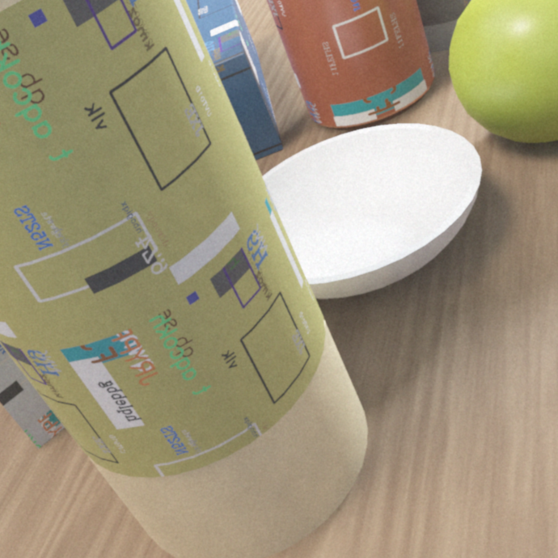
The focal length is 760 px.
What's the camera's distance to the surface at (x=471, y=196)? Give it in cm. 25.4 cm
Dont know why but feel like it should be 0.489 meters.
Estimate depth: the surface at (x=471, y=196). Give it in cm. 25.4 cm
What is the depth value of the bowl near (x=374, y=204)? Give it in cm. 31 cm
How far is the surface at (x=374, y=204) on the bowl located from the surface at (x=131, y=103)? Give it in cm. 18.4 cm
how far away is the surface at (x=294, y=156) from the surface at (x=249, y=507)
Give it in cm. 16.8 cm
